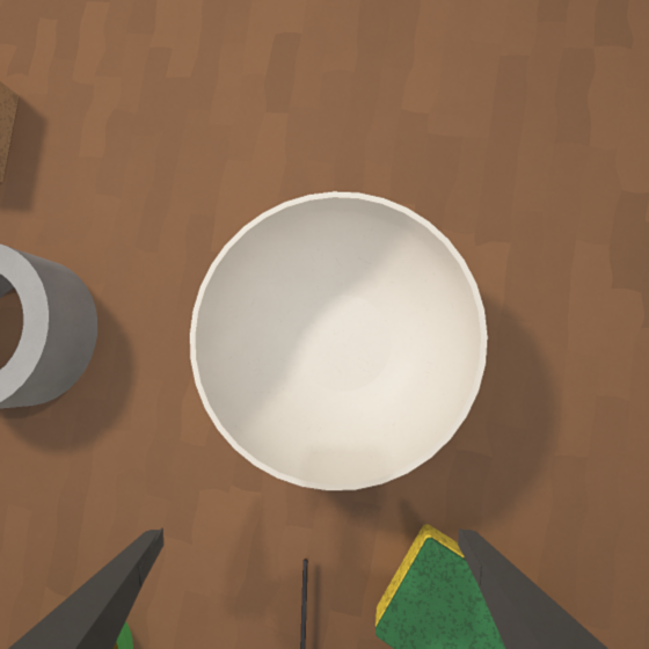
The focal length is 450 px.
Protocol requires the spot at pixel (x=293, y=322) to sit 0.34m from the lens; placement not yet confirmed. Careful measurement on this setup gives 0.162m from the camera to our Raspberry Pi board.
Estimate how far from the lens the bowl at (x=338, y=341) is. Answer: Relative to the camera, the bowl at (x=338, y=341) sits at a depth of 0.298m.
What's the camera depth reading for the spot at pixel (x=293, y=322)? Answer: The spot at pixel (x=293, y=322) has a depth from the camera of 0.303m.
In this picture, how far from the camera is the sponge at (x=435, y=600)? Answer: The sponge at (x=435, y=600) has a depth from the camera of 0.249m.
